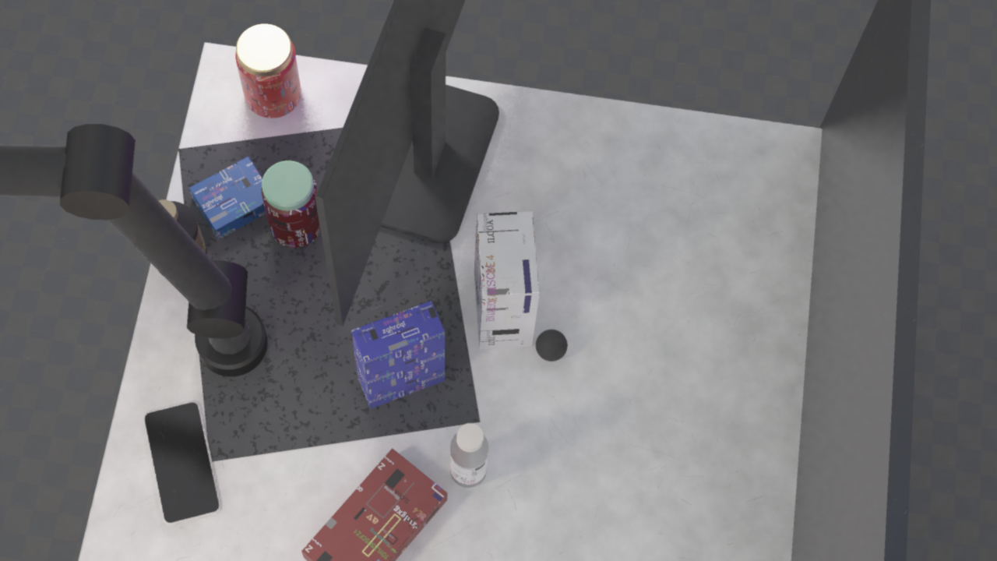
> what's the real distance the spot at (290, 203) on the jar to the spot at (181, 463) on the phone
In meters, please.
0.34 metres
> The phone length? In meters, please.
0.14 metres
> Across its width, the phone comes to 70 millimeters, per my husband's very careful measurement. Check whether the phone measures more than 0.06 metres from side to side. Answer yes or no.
yes
